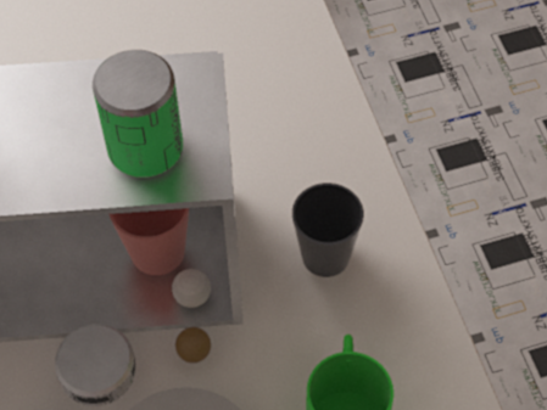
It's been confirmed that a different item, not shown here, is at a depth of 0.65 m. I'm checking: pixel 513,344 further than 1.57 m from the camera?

yes

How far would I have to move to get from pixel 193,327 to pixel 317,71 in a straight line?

0.4 m

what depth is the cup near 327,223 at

1.44 m

